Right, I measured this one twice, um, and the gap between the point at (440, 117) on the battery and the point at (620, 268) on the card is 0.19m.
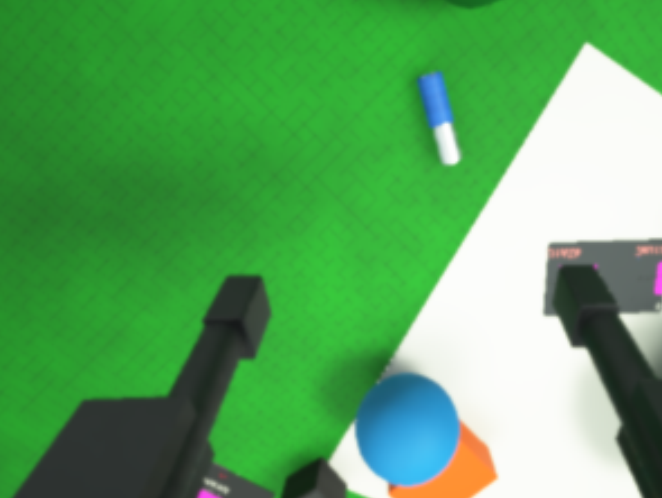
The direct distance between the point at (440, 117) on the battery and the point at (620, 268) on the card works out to 0.19m.
